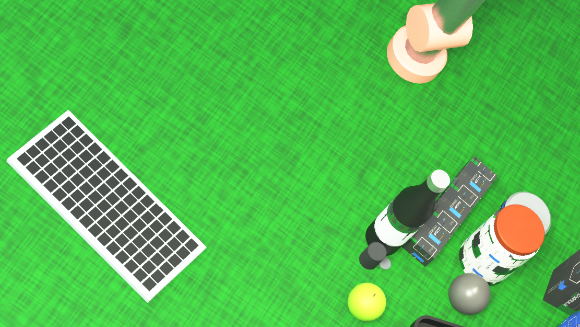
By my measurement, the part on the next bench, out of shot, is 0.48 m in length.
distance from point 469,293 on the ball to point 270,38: 0.54 m
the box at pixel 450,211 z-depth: 2.51 m
